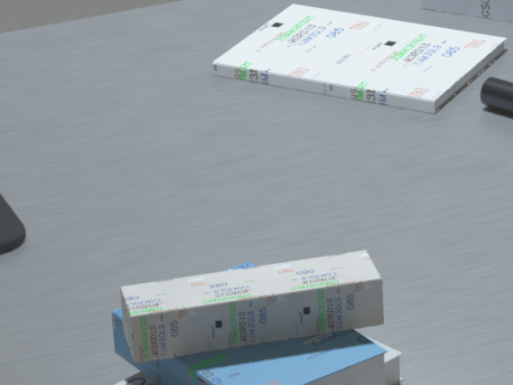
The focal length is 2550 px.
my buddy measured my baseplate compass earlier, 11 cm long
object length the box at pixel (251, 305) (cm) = 19
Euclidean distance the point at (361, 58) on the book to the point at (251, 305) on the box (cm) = 63
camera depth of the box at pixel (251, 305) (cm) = 180
